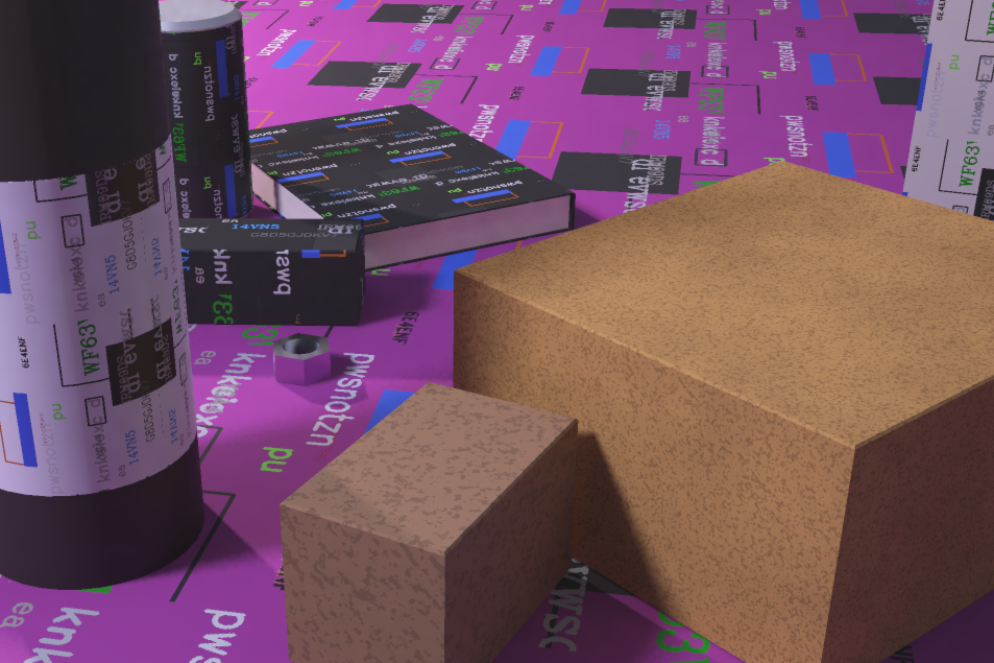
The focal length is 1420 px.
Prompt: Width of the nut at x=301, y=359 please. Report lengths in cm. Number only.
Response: 2.6

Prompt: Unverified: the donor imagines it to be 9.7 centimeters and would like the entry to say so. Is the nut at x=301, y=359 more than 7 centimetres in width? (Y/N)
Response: N

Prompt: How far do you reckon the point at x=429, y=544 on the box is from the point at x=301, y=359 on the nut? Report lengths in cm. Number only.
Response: 23.8

